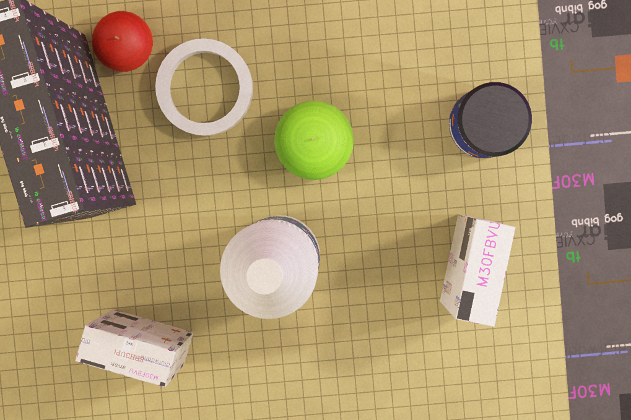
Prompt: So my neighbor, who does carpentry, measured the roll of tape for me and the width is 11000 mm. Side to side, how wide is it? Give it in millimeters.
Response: That 11000 mm doesn't fit this picture. I'd estimate 102 mm.

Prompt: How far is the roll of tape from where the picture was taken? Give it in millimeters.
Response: 1391 mm

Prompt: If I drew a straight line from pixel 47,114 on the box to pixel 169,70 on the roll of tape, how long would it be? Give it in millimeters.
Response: 290 mm

